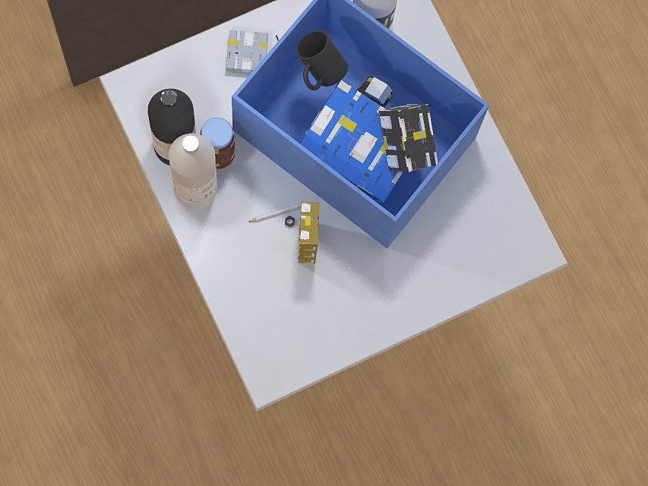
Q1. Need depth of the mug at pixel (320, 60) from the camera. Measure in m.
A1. Approx. 3.46 meters

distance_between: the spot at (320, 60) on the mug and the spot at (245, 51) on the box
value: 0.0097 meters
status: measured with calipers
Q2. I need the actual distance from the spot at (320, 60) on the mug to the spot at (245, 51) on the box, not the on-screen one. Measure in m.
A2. 0.0097 meters can't be right. It looks like about 0.26 meters.

